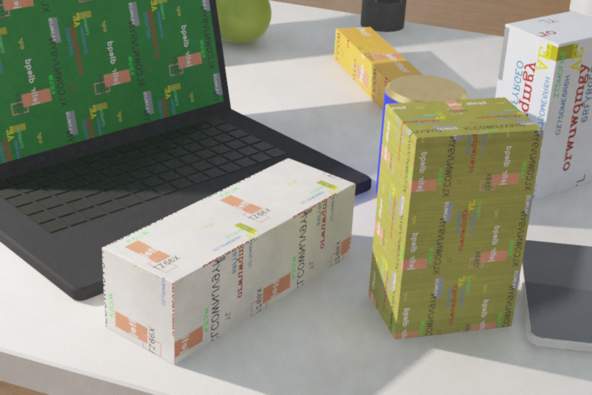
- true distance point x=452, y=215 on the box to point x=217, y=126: 403 mm
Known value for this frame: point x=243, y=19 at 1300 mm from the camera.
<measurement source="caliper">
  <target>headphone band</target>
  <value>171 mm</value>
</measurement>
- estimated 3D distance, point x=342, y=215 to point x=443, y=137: 164 mm
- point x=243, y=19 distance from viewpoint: 1300 mm
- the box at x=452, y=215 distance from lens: 740 mm
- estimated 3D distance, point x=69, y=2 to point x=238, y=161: 212 mm
